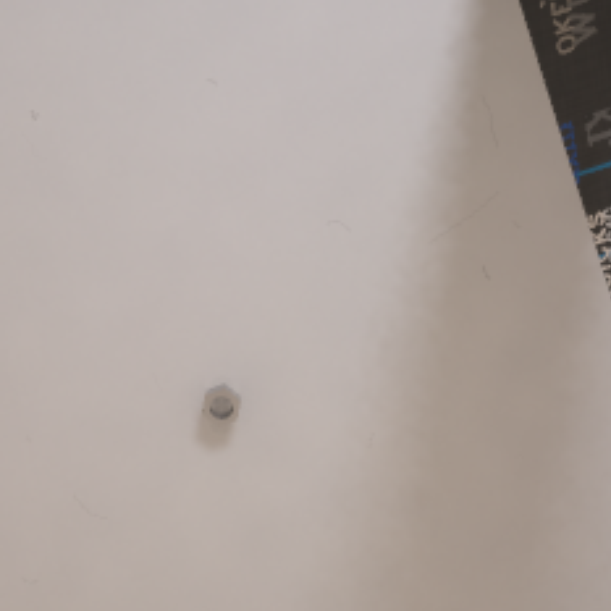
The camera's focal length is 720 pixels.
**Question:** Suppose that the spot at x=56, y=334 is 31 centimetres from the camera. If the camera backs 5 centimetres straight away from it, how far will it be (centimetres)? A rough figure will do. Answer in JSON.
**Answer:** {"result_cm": 36}

